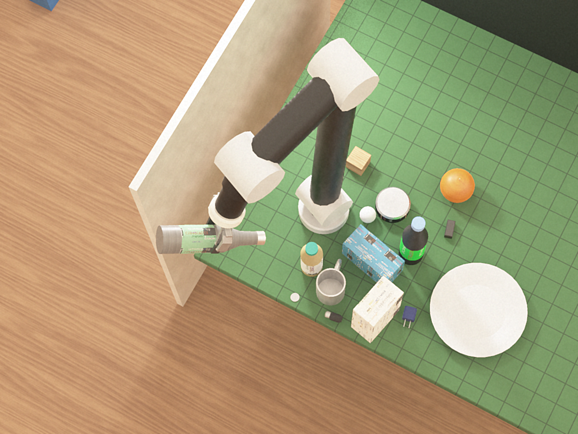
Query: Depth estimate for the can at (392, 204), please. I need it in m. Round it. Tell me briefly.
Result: The can at (392, 204) sits 2.9 metres from the camera.
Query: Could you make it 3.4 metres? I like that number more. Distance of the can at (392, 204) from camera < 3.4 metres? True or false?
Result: True.
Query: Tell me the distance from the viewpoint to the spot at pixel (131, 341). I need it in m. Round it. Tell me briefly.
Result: The spot at pixel (131, 341) is at a depth of 3.5 metres.
